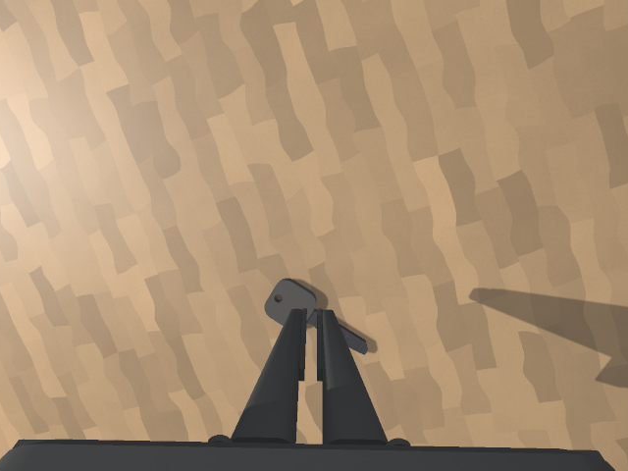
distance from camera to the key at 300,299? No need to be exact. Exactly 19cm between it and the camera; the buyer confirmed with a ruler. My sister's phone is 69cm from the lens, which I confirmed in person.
19cm
